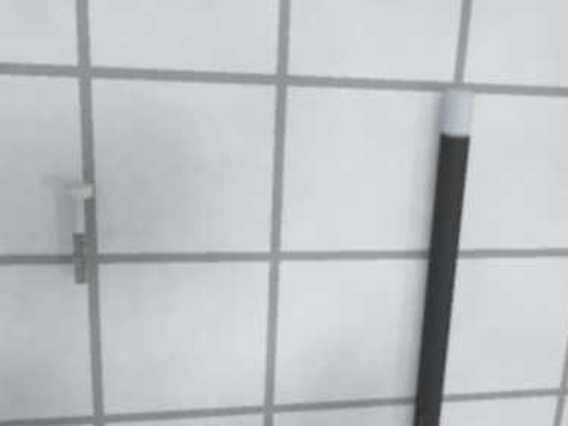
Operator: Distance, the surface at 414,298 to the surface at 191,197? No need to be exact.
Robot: The distance is about 7cm.
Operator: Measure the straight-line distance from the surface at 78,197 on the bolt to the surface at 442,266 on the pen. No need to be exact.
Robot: 10cm
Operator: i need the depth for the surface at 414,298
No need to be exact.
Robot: 18cm from the camera.
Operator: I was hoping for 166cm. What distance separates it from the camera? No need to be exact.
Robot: About 18cm from the camera.
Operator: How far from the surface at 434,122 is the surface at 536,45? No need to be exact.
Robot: It comes to 4cm.
